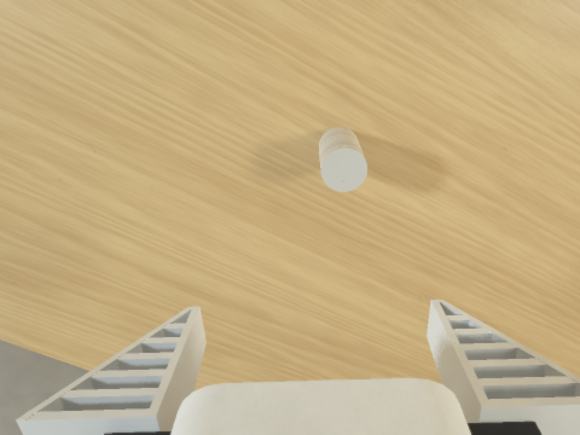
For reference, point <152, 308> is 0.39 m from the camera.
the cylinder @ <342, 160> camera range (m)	0.27
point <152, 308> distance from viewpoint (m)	0.39
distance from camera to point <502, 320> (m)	0.38
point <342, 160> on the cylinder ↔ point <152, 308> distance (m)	0.23
